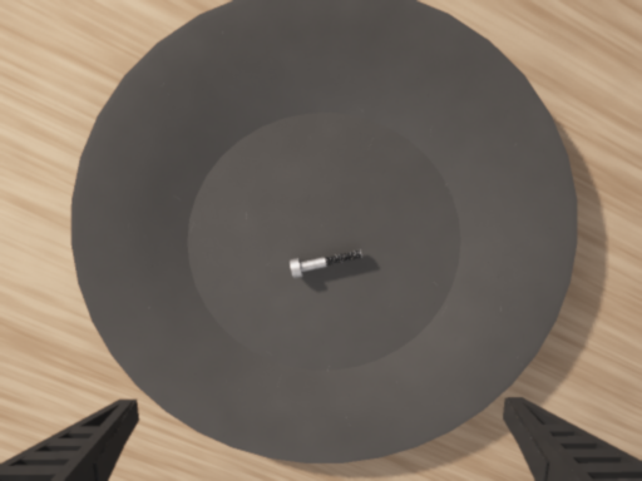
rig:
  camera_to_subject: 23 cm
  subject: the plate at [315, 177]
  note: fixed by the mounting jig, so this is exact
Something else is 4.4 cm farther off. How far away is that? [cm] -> Going by the figure you gave, it's 27.4 cm.
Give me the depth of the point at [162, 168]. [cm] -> The point at [162, 168] sits 22.2 cm from the camera.
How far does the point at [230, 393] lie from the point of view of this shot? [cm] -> Measured from the camera, the point at [230, 393] is 25.9 cm away.
